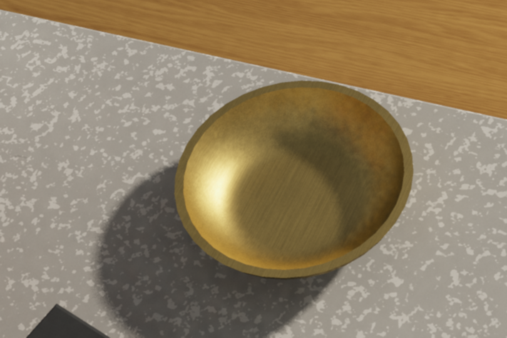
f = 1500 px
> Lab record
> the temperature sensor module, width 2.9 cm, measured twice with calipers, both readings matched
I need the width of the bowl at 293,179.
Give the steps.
Distance ≈ 49.1 cm
Endpoints: (177, 207), (410, 152)
Span in pixels = √((410 - 177)² + (207 - 152)²) = 239 px
Physical span = distance · span in pixels / focal length = 49.1 · 239 / 1500 = 7.8 cm
